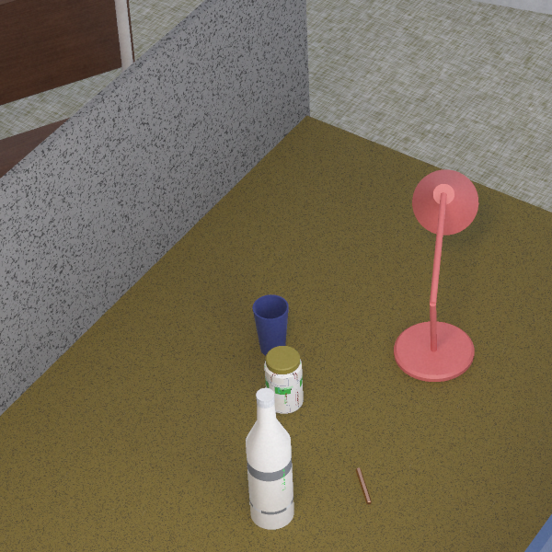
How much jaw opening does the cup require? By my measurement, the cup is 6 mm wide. It looks closer to 6 centimetres, so I'd double-check that 6 mm.
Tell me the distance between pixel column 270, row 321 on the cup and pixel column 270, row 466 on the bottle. 41 centimetres
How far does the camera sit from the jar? 368 centimetres
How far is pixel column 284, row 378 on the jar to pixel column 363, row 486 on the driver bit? 24 centimetres
